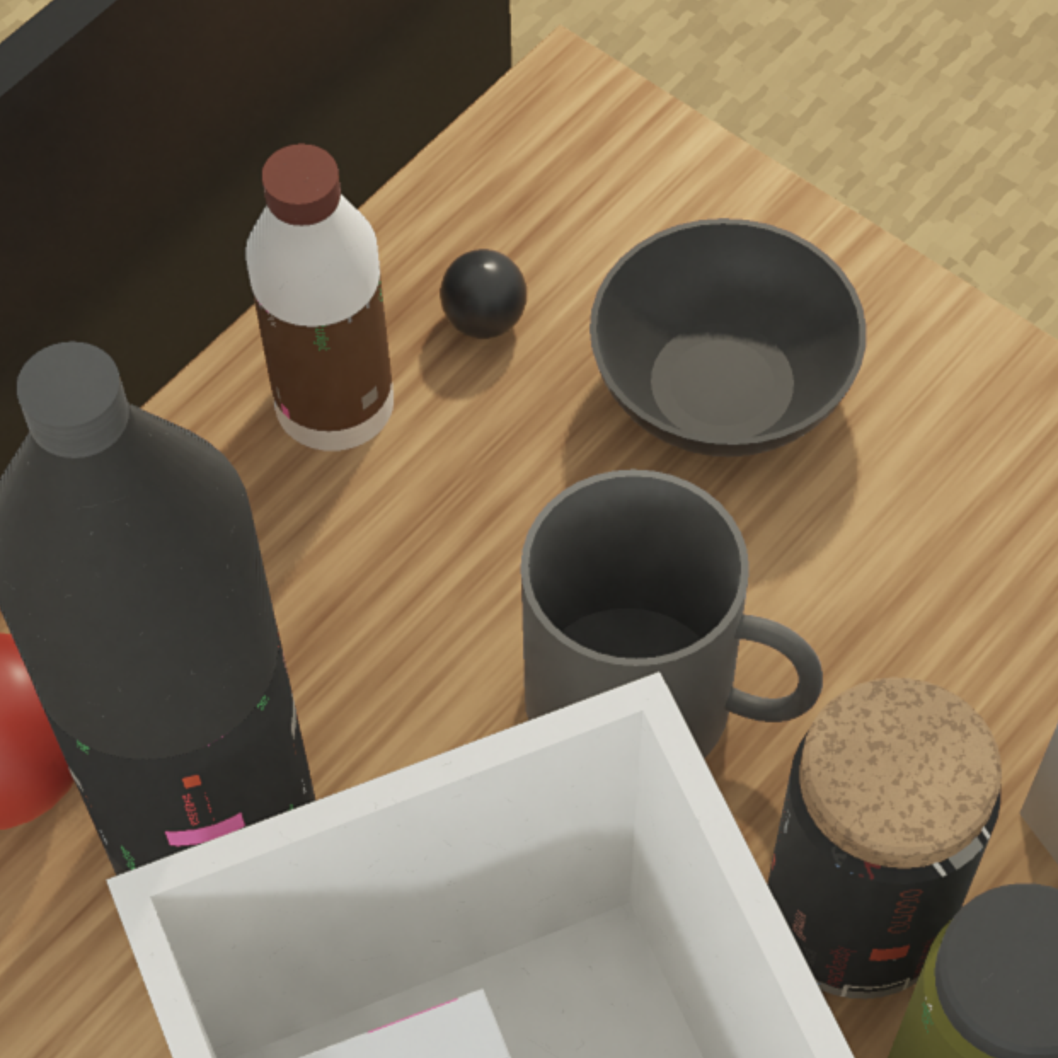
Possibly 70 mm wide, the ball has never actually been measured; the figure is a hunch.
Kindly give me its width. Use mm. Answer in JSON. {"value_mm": 38}
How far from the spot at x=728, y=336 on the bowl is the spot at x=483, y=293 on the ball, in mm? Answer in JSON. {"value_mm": 116}
